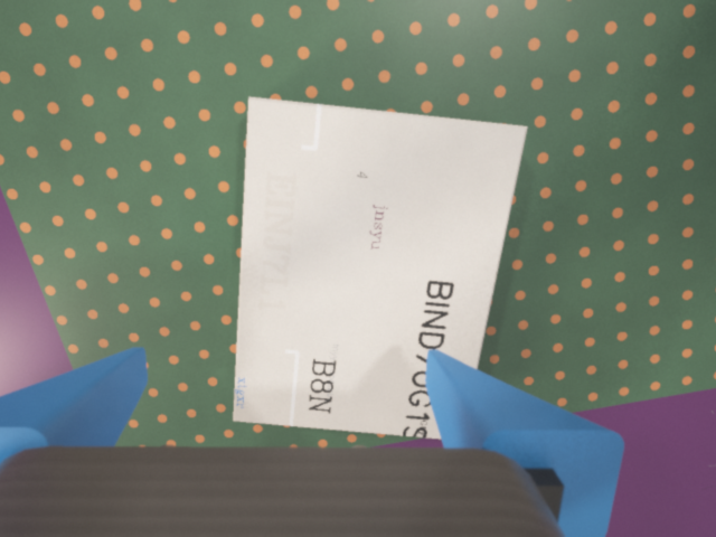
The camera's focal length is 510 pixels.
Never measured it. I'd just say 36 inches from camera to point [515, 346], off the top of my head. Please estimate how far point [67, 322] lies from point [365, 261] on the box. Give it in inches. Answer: 4.9 inches
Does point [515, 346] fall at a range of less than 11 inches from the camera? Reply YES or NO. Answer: YES
